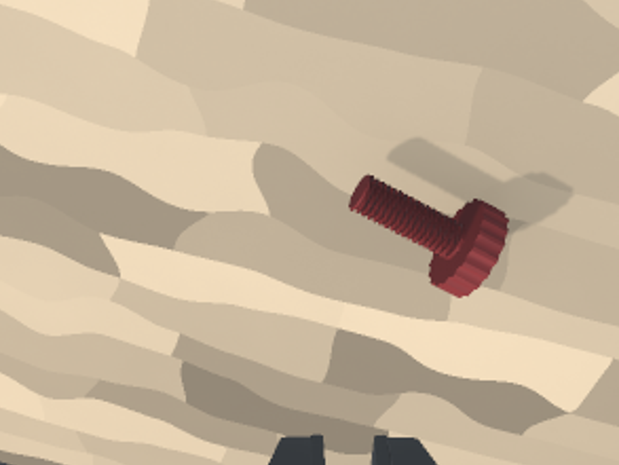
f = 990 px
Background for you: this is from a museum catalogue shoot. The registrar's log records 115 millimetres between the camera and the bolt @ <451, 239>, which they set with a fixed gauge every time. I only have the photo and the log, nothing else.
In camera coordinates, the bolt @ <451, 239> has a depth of 115 millimetres.
